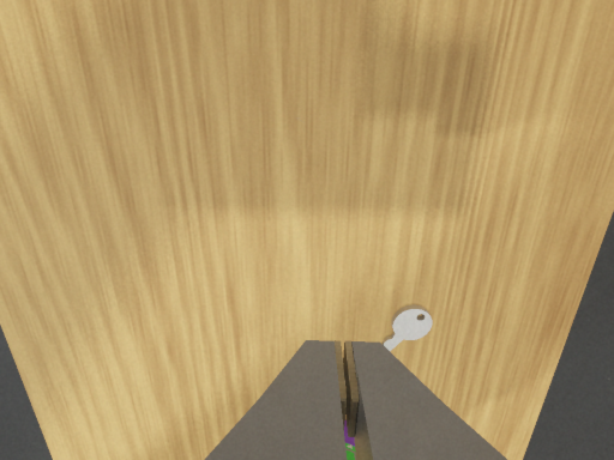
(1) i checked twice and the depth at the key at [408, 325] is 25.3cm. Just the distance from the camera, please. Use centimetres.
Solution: 25.3
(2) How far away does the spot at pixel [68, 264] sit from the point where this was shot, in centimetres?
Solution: 23.2
